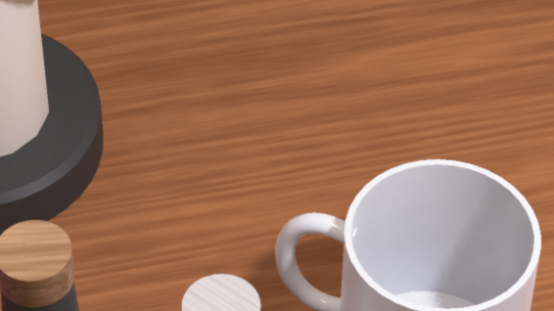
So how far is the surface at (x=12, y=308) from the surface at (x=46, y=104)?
30.3 cm
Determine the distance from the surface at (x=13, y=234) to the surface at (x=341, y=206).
33.7 cm
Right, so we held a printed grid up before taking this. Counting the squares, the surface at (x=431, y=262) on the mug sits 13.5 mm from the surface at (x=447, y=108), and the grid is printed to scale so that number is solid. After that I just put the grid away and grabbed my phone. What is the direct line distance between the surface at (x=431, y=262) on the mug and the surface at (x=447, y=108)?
About 13.5 cm, going by the photo. Is 13.5 mm a typo?
